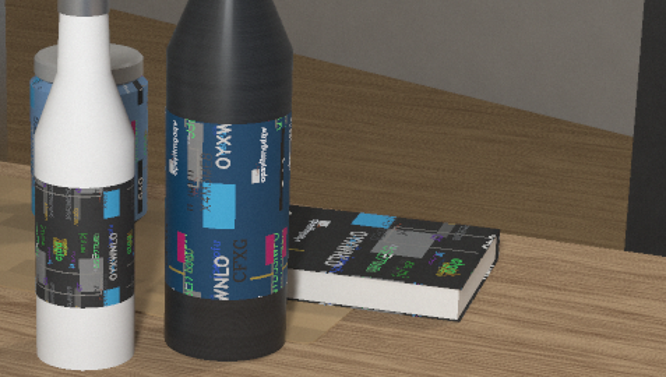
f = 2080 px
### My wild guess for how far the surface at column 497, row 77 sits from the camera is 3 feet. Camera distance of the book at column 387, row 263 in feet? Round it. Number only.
5

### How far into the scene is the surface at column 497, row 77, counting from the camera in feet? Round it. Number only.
17

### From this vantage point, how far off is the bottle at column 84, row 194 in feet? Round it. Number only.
4

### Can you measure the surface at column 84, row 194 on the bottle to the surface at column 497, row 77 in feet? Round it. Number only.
13

